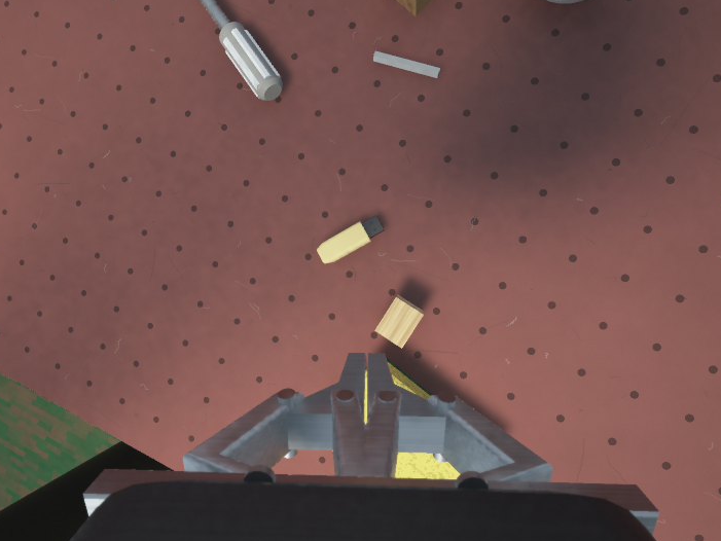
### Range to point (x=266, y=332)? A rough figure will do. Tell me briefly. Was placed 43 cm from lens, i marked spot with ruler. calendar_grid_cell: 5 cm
Depth: 43 cm.

